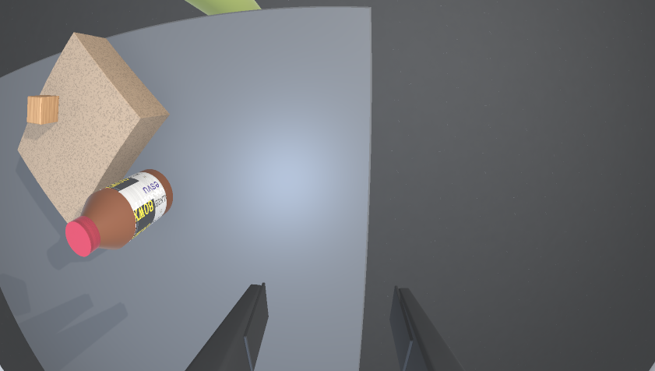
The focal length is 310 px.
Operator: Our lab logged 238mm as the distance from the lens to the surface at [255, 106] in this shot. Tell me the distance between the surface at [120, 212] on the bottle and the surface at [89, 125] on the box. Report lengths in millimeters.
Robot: 82mm
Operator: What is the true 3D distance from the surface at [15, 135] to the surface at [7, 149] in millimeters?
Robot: 33mm
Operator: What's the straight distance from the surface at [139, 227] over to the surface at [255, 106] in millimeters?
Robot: 133mm
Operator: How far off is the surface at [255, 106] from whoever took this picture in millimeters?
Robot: 238mm
